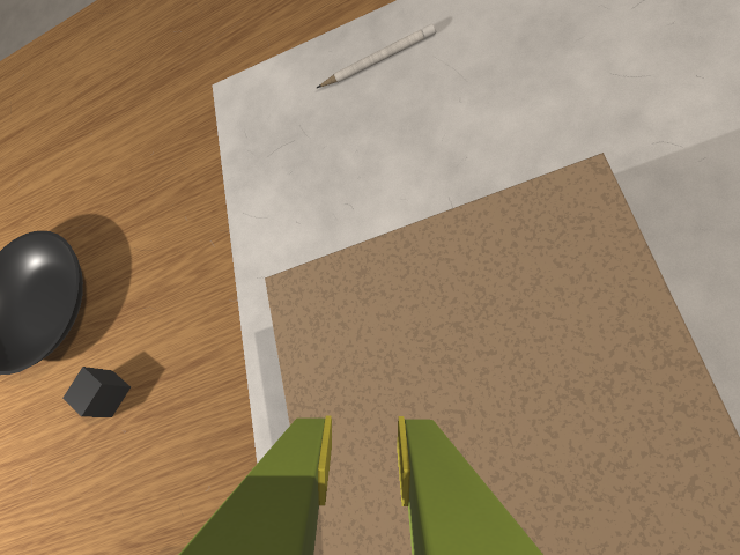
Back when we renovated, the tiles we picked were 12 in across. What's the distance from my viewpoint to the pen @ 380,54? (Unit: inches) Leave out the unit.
16
